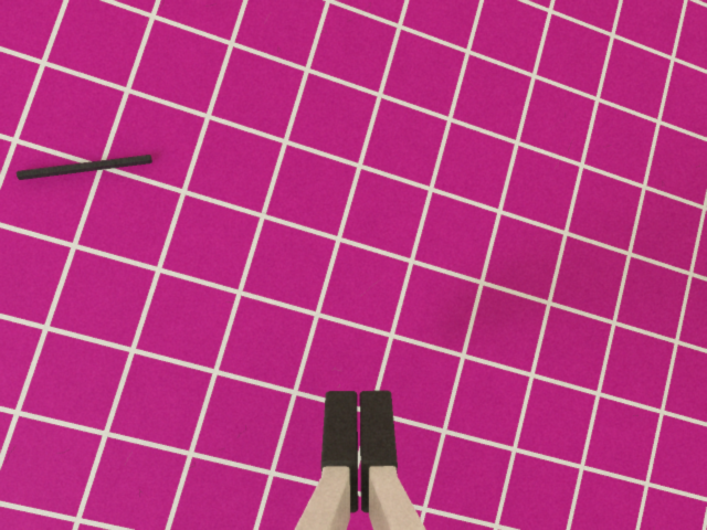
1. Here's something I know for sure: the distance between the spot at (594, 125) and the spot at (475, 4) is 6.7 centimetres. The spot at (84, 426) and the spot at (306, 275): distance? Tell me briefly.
8.8 centimetres
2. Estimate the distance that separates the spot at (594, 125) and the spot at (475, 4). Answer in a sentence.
No need to estimate: it's 6.7 centimetres.
